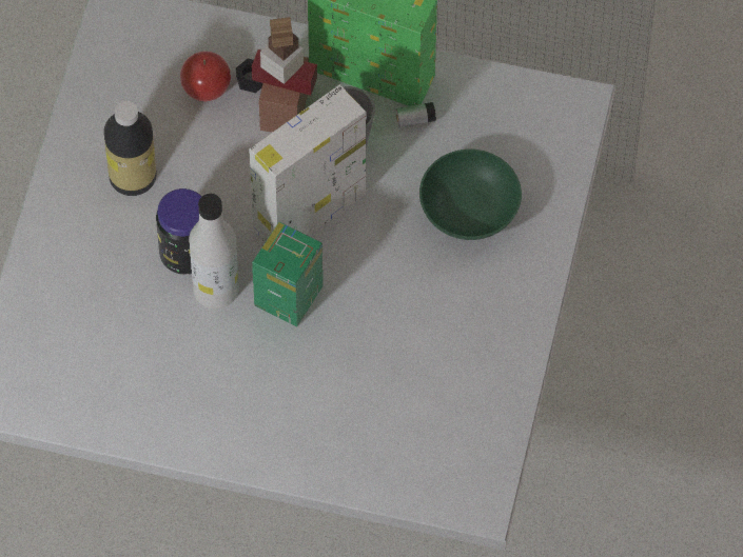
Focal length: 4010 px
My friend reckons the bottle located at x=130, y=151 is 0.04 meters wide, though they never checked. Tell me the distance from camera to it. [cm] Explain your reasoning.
True span: about 6.2 cm
Opposite edges: (105, 150), (152, 146)
Apparent span = sqrt((152 - 105)^2 + (150 - 146)^2) = 47 px
Distance from the camera = focal length * true span / apparent span = 4010 * 6.2 / 47 = 529.0 cm
